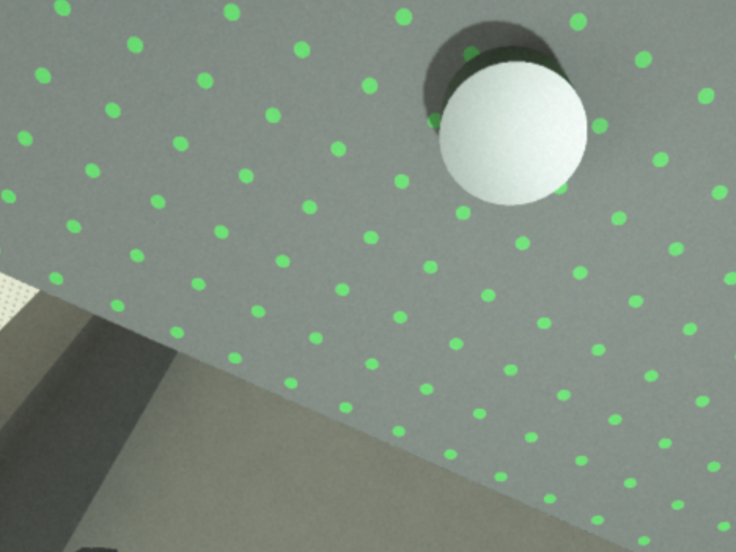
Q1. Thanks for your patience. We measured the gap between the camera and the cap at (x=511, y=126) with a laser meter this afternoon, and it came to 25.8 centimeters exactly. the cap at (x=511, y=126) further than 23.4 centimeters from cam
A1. yes

